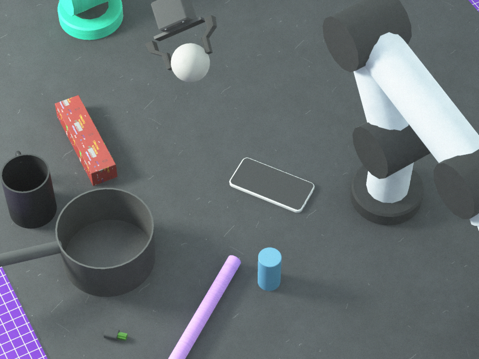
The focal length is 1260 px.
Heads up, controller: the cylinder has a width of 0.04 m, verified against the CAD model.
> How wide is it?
0.04 m
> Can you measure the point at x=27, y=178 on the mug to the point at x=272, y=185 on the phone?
0.46 m
